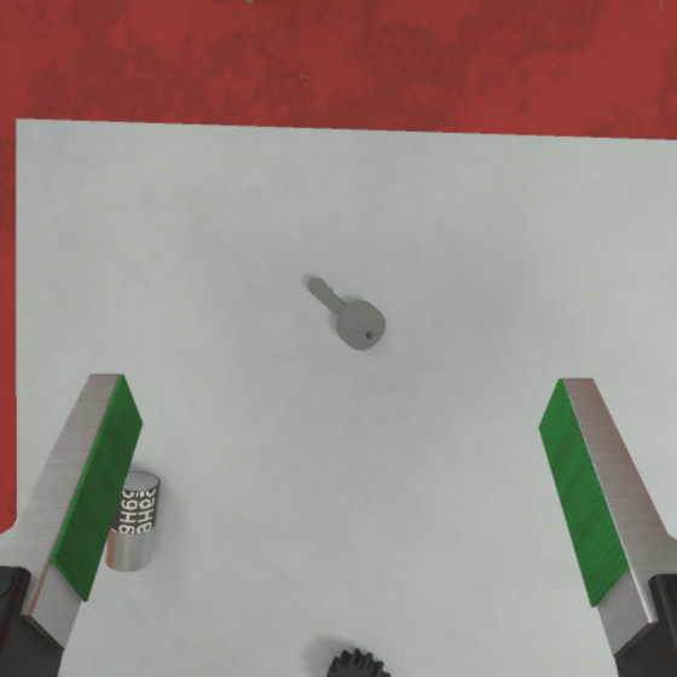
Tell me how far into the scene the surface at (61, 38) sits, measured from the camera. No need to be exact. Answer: It's roughly 32 cm from the lens.
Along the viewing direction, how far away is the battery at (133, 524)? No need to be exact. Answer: Its depth is about 32 cm.
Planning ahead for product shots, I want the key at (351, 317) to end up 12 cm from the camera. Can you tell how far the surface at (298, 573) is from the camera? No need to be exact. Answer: The depth is 32 cm.
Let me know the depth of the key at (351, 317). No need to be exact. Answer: It's about 29 cm away.
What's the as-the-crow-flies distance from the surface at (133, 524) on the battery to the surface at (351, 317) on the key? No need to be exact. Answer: Looks like 17 cm.
